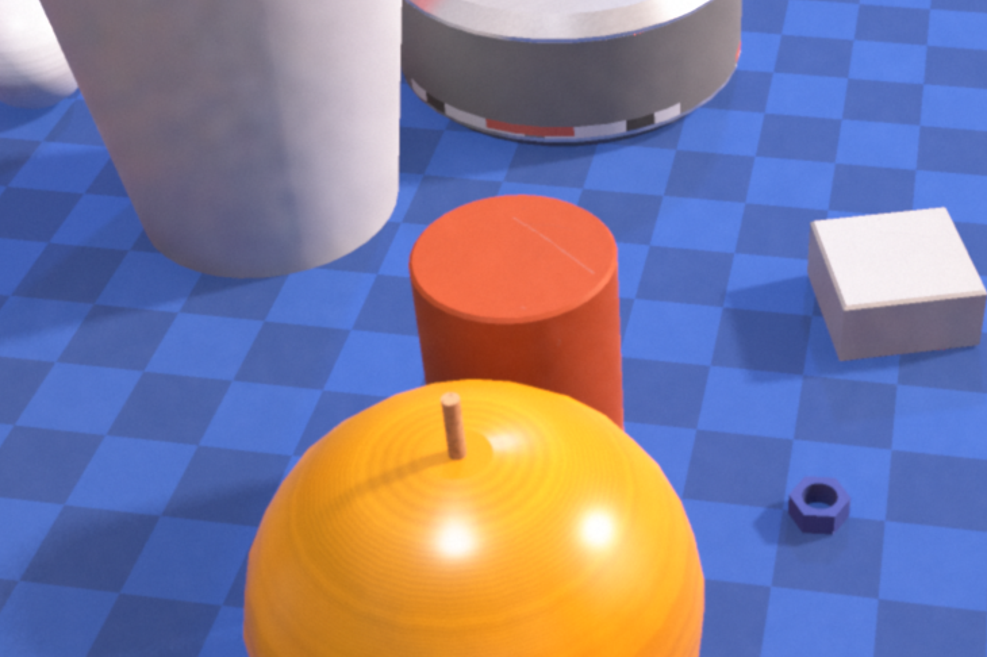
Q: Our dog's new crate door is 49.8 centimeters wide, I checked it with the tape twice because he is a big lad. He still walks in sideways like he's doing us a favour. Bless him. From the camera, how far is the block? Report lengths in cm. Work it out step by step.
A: True size ≈ 3.3 cm
Edge pixels: (814, 292), (976, 274)
Size in pixels = √((976 - 814)² + (292 - 274)²) = 163 px
Focal length ≈ 1650 px
Distance = focal length × true size / size in pixels = 1650 × 3.3 / 163 = 33.4 cm
